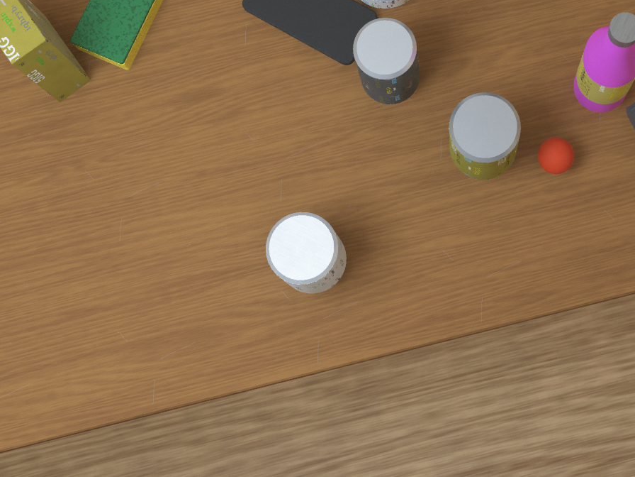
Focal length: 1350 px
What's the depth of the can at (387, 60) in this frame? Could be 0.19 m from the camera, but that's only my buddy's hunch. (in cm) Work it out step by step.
Real size ≈ 6.3 cm
Edge pixels: (358, 69), (417, 52)
Size in the image = √((417 − 358)² + (69 − 52)²) = 61 px
Distance = focal length × real size / size in the image = 1350 × 6.3 / 61 = 139.4 cm
